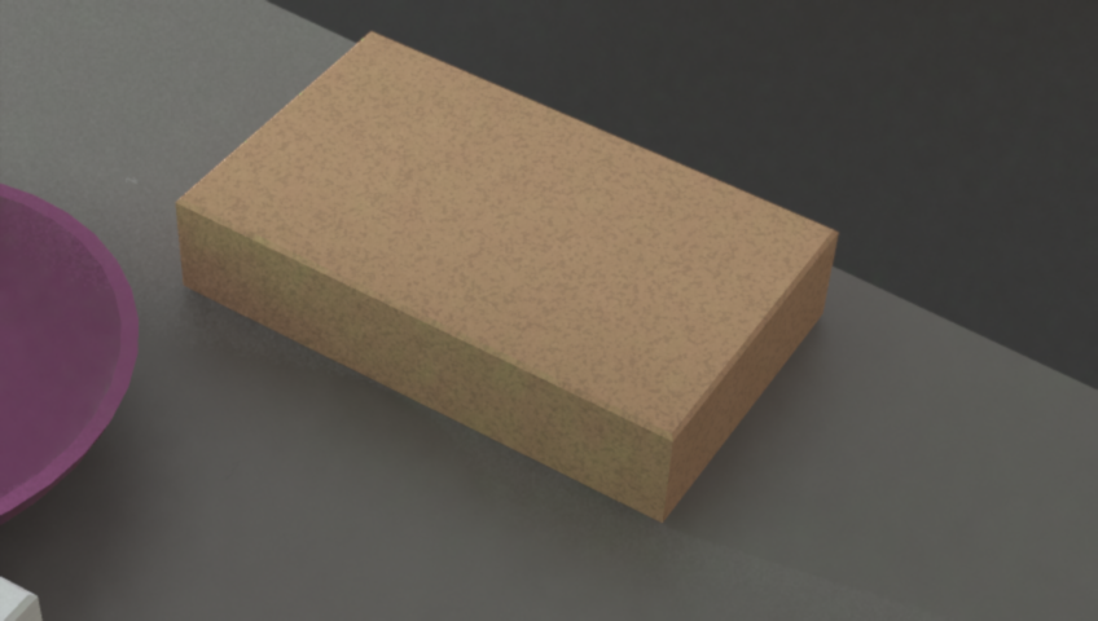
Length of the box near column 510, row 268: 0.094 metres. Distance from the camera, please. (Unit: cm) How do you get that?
True size ≈ 9.4 cm (as stated)
Endpoints: (254, 133), (767, 386)
Size in pixels = √((767 - 254)² + (386 - 133)²) = 572 px
Focal length ≈ 2180 px
Distance from the camera = focal length · true size / size in pixels = 2180 · 9.4 / 572 = 35.8 cm
